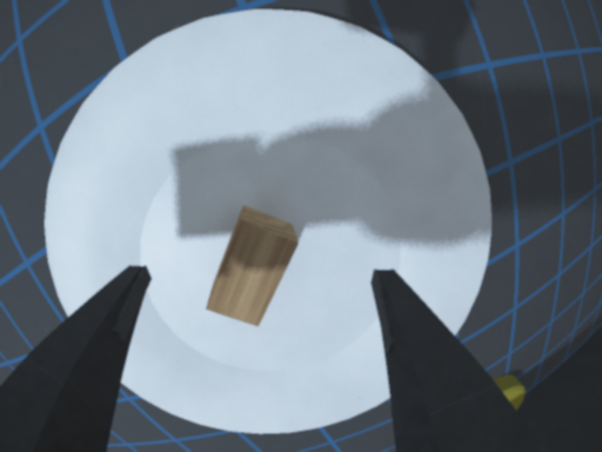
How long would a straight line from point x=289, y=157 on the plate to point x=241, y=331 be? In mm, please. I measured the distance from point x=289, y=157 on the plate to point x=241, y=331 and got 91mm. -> 91mm
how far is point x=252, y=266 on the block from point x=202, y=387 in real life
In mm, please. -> about 96mm
